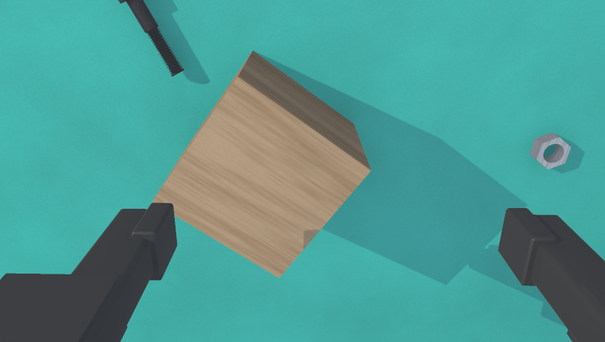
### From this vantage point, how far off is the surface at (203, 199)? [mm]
Looks like 160 millimetres.

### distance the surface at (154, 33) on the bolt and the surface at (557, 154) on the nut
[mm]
roughly 175 millimetres

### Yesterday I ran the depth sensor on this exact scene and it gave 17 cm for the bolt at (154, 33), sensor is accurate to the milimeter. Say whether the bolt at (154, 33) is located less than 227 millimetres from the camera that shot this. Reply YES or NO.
YES

